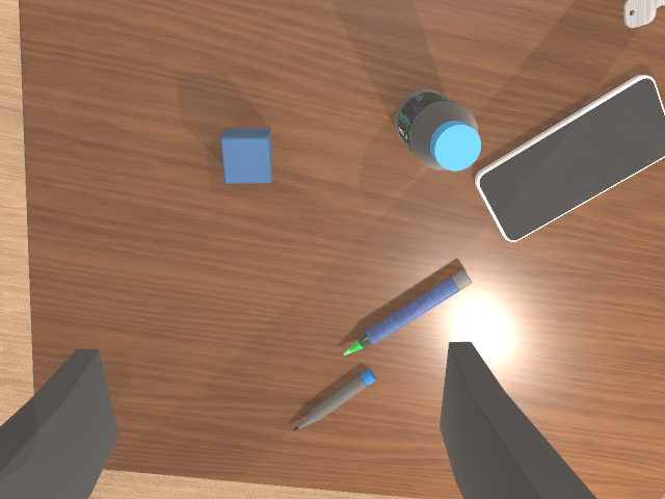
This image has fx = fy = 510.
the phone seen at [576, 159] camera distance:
42.9cm
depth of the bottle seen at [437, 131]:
32.8cm
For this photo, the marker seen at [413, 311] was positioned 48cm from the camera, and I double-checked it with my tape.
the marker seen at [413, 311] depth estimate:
48cm
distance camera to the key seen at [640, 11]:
39.2cm
